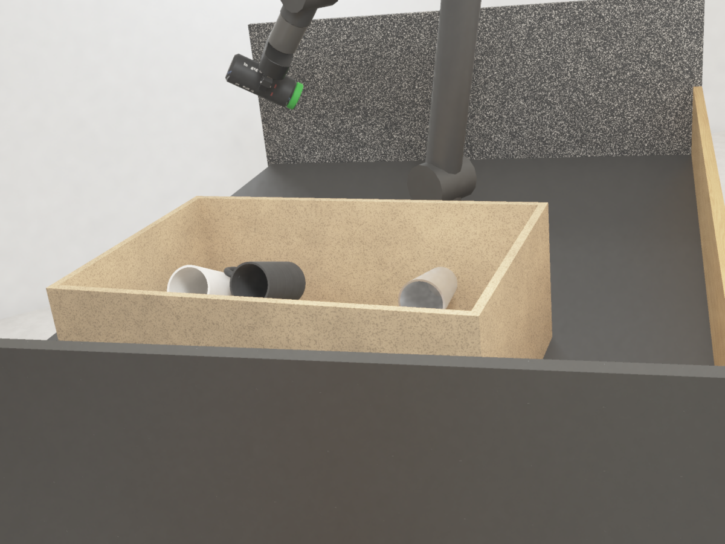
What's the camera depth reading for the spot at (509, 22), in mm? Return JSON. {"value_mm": 2318}
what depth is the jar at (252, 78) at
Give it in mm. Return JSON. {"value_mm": 1933}
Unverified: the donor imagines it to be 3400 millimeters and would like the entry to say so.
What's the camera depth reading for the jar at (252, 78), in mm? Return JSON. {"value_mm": 1933}
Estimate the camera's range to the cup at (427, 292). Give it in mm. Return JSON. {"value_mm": 1460}
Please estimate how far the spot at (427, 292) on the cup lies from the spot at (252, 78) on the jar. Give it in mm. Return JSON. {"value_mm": 712}
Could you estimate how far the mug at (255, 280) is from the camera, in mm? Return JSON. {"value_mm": 1476}
